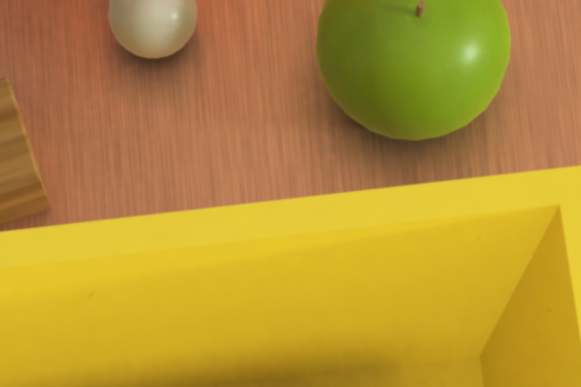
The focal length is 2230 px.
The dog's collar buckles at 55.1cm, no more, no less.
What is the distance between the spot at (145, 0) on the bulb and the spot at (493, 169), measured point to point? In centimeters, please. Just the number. 13.8
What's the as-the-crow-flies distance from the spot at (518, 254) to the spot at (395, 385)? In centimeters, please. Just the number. 16.4
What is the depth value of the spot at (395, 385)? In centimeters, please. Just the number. 77.3
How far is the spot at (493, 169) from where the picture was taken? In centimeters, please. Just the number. 79.6
